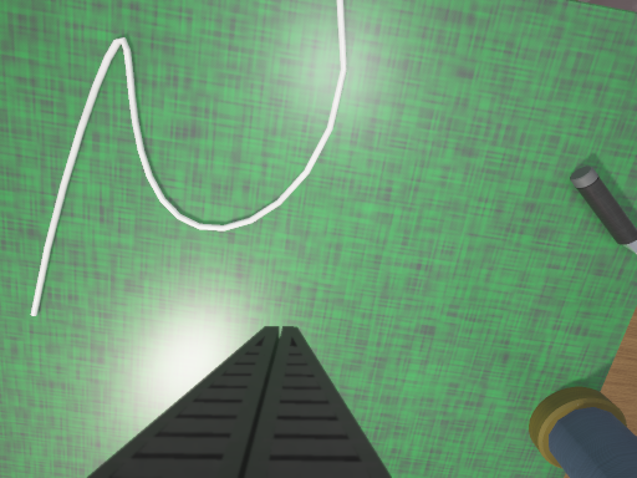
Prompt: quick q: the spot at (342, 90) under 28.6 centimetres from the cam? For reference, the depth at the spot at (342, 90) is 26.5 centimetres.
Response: yes

